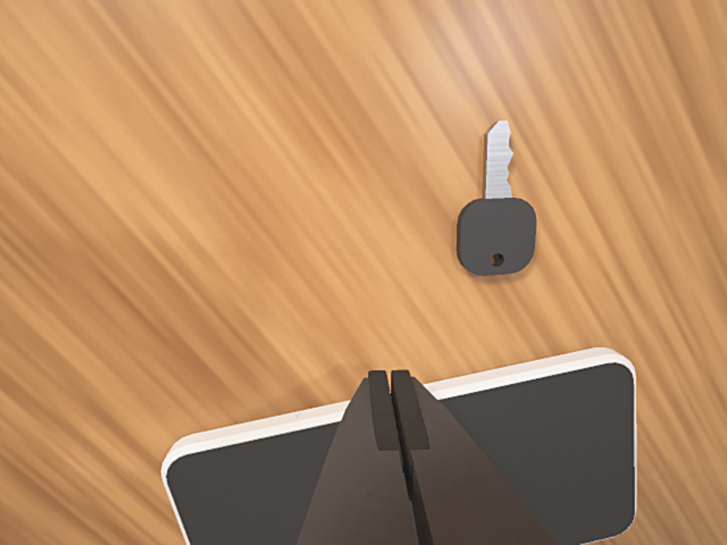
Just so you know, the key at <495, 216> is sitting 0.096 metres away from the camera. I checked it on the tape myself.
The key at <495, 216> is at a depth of 0.096 metres.
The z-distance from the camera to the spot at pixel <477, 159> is 0.095 metres.
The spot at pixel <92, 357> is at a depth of 0.099 metres.
